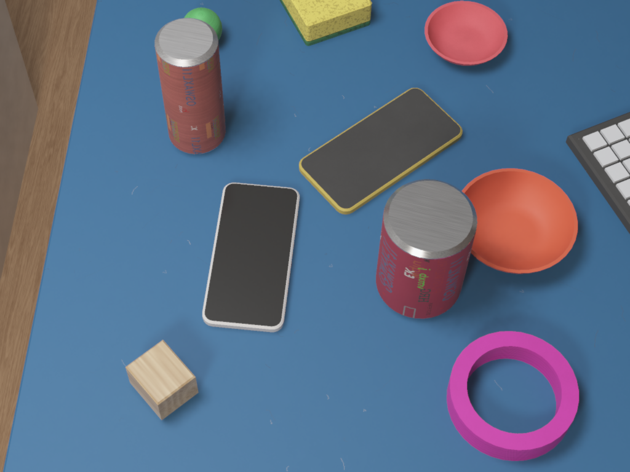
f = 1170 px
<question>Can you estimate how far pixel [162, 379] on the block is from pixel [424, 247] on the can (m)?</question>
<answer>0.232 metres</answer>
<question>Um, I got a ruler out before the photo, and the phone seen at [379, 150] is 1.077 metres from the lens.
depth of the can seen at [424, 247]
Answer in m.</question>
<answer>0.906 metres</answer>
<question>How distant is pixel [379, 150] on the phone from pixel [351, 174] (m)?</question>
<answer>0.037 metres</answer>
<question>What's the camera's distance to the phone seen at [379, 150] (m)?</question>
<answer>1.077 metres</answer>
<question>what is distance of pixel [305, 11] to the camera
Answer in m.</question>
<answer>1.131 metres</answer>
